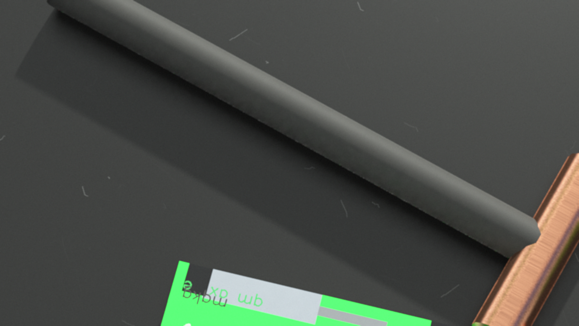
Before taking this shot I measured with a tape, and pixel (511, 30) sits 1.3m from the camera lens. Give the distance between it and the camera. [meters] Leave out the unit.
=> 1.3
